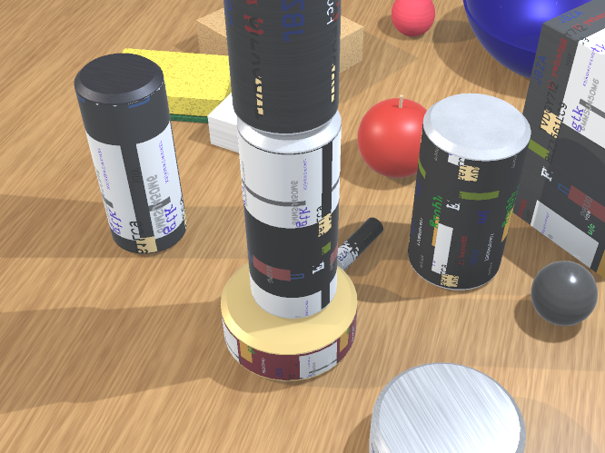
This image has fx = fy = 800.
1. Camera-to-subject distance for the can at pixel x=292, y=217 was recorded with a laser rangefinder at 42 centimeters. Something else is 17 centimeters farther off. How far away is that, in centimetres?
59
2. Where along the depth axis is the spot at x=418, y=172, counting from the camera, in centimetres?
50.7
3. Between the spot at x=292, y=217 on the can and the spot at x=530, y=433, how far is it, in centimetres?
19.4
